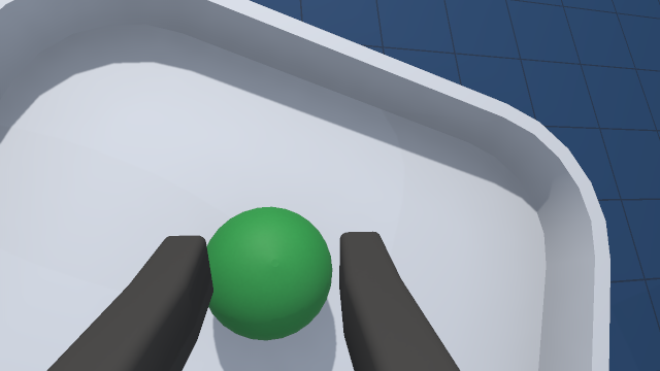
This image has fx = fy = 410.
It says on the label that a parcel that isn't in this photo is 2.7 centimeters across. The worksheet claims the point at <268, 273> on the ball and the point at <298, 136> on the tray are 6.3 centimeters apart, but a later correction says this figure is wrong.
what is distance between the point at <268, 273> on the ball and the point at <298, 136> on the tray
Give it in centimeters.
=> 7.2 centimeters.
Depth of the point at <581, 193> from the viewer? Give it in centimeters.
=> 15.8 centimeters.
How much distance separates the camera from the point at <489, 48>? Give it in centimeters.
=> 20.8 centimeters.
